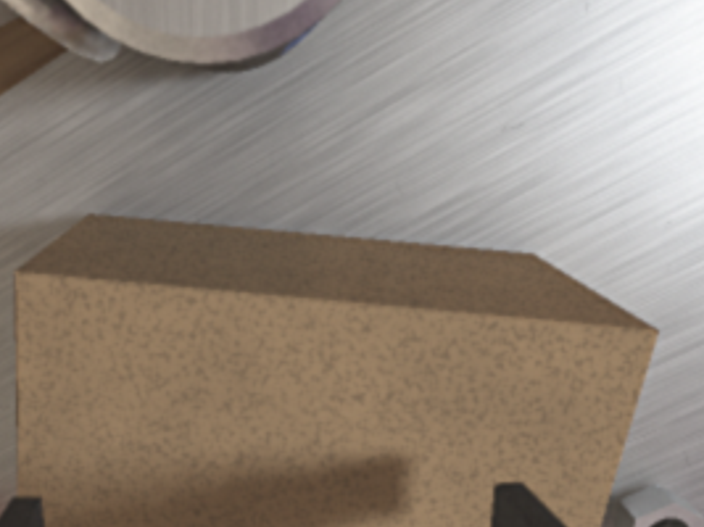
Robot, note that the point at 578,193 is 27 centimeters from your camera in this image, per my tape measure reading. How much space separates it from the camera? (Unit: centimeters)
27
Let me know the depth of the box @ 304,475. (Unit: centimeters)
18.8
